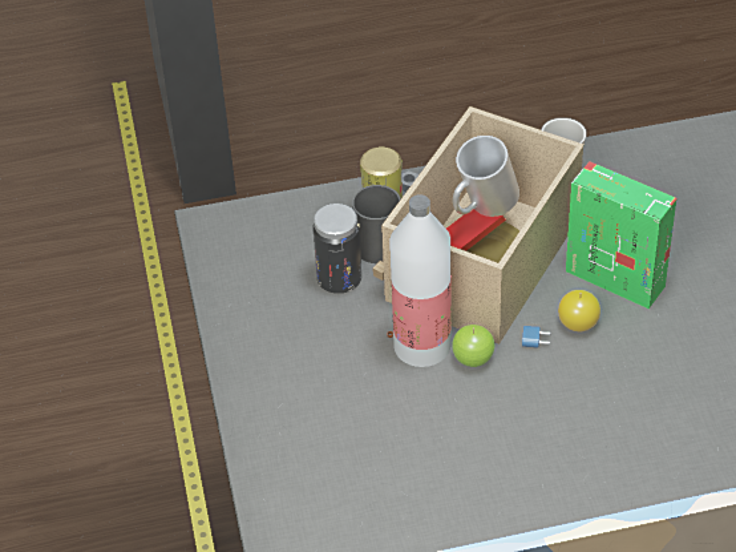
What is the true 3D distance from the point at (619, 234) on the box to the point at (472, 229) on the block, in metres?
Around 0.25 m.
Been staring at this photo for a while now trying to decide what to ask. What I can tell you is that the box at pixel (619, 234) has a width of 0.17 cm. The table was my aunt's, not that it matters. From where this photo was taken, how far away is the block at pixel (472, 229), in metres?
Around 2.78 m.
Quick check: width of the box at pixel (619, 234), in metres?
About 0.17 m, going by the photo. Is 0.17 cm a typo?
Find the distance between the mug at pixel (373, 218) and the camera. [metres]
Around 2.74 m.
